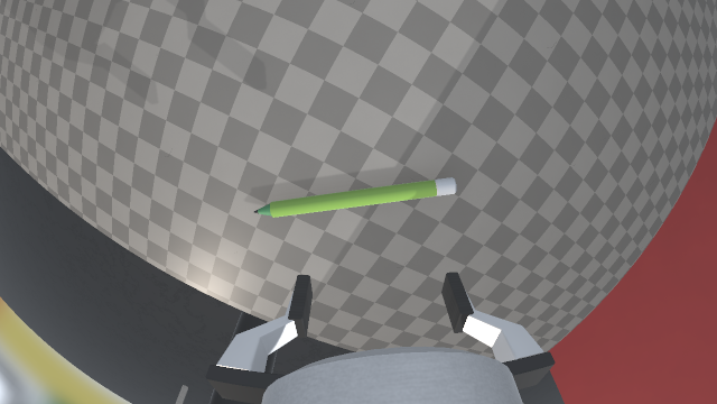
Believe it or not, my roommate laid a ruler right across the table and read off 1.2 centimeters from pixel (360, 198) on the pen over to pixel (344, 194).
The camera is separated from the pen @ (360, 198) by 21.1 centimeters.
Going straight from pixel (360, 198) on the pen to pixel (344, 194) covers 1.2 centimeters.
